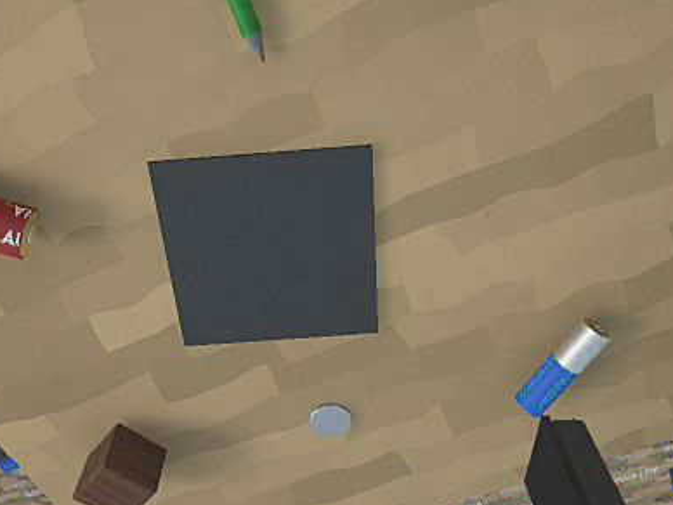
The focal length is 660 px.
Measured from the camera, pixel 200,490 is 34 cm away.
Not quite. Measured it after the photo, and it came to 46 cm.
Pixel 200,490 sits 46 cm from the camera.
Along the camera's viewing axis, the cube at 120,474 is 40 cm out.
